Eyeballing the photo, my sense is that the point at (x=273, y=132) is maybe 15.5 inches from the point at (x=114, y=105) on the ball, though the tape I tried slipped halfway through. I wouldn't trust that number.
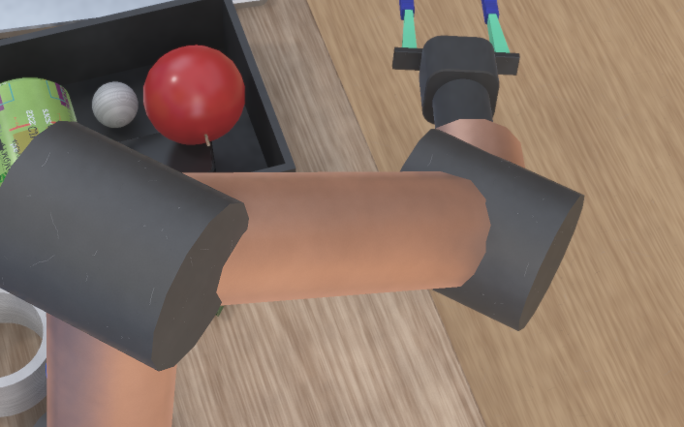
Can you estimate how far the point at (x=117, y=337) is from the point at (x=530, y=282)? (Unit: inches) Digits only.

12.1

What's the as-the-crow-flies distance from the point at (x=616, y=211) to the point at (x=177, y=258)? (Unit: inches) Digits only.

61.7

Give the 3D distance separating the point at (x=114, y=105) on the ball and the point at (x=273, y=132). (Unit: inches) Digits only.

5.9

